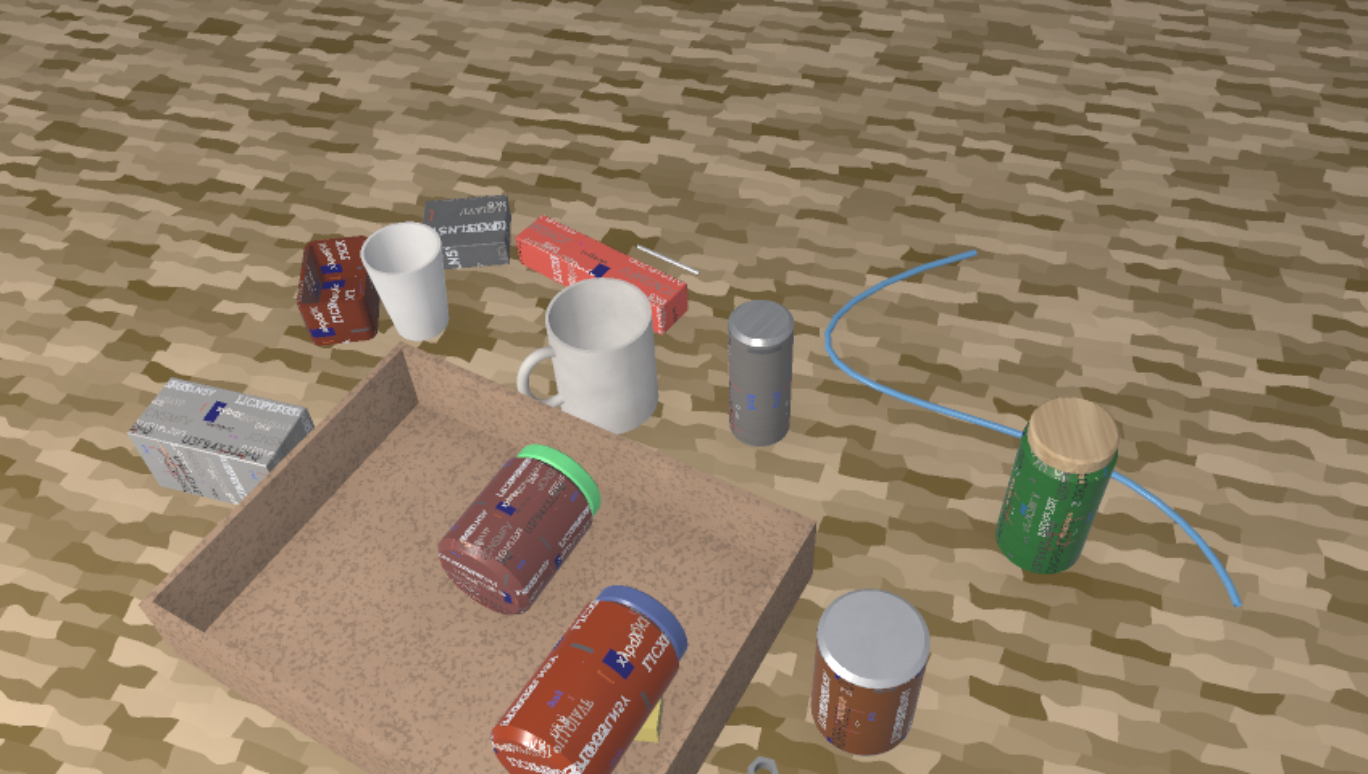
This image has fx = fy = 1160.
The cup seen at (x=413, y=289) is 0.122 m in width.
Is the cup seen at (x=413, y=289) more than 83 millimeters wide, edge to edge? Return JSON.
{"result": true}
